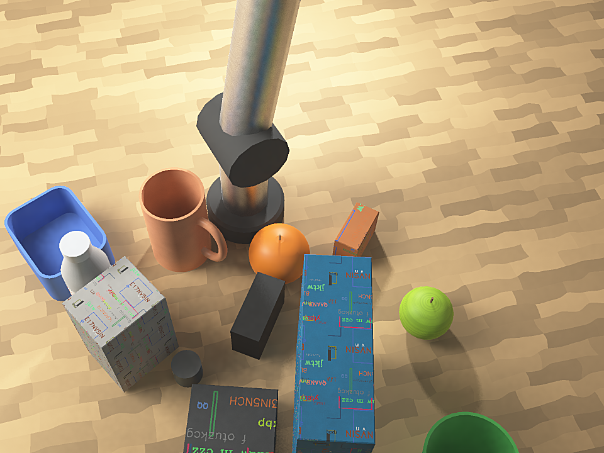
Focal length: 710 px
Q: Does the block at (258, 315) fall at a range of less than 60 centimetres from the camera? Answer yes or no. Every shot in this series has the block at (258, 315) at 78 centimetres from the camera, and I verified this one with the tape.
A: No
